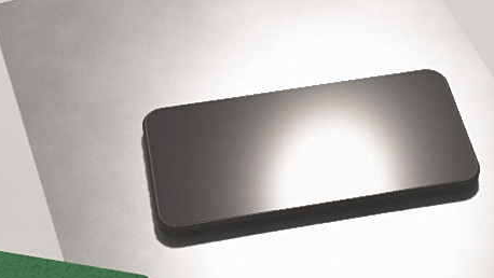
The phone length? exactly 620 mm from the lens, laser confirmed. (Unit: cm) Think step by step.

Depth ≈ 62.0 cm (your figure)
Opposite edges: (150, 175), (464, 125)
Apparent size = √((464 − 150)² + (175 − 125)²) = 318 px
Focal length ≈ 1140 px
Actual size = depth × apparent size ÷ focal length = 62.0 × 318 ÷ 1140 = 17.3 cm
